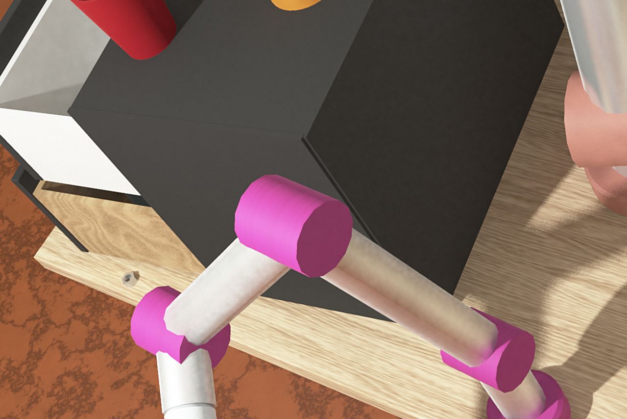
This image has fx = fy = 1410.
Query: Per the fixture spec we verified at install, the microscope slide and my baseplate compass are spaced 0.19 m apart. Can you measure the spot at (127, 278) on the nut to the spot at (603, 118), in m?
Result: Approx. 0.63 m
